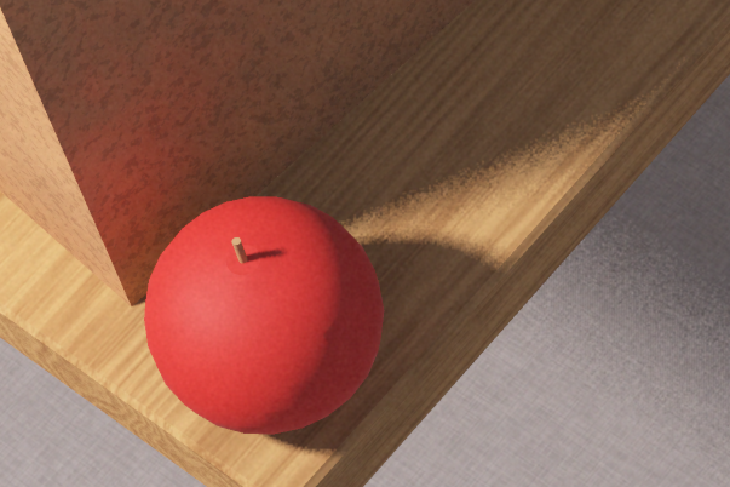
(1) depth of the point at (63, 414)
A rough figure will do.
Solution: About 1.79 m
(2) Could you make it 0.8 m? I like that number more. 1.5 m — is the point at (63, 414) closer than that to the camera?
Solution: Nope
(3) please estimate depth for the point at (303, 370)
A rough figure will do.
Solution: About 0.96 m
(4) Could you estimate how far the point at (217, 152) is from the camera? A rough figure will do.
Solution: About 1.02 m
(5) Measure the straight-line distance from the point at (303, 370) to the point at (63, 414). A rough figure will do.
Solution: About 0.84 m
